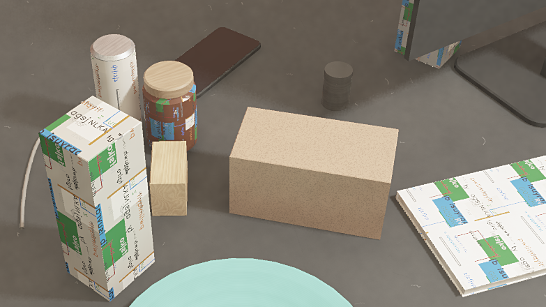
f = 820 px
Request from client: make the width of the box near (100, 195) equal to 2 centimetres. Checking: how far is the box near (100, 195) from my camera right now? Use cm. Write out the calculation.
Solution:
Physical size ≈ 9.5 cm
Edge pixels: (54, 208), (147, 188)
Size in pixels = √((147 − 54)² + (208 − 188)²) = 95 px
Distance from the camera = focal length × physical size / size in pixels = 820 × 9.5 / 95 = 82.0 cm
